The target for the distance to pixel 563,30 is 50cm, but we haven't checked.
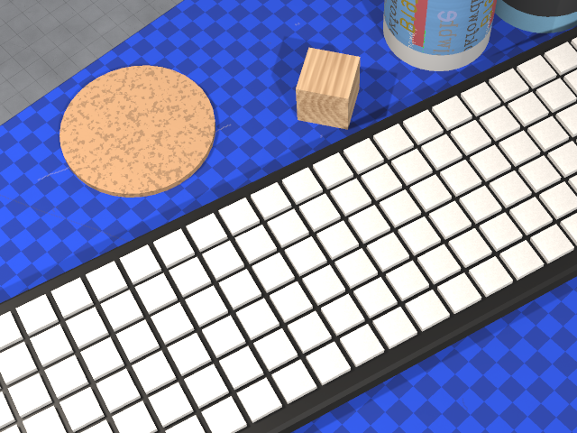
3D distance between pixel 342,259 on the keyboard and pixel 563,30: 21.1cm
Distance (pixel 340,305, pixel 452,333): 5.7cm
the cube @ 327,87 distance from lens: 59.2cm
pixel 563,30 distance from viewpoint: 64.2cm
